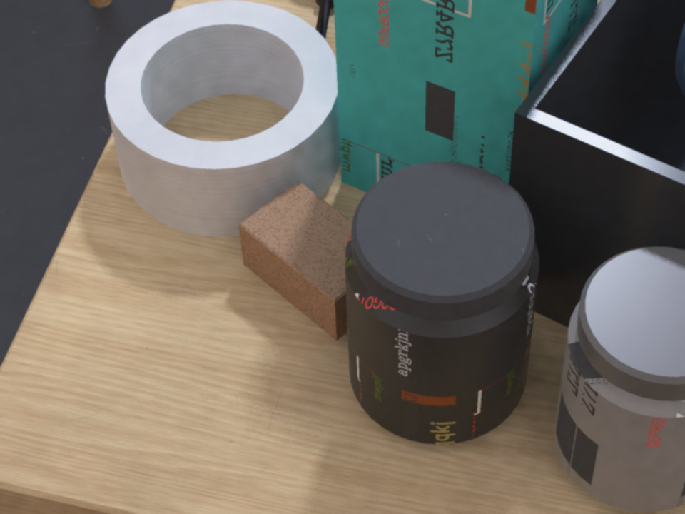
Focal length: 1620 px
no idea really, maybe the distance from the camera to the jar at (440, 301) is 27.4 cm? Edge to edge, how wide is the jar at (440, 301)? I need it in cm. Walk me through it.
Depth ≈ 63.8 cm
Edge pixels: (346, 303), (534, 303)
Apparent size = 534 - 346 = 188 px
Real size = depth · apparent size / focal length = 63.8 · 188 / 1620 = 7.4 cm
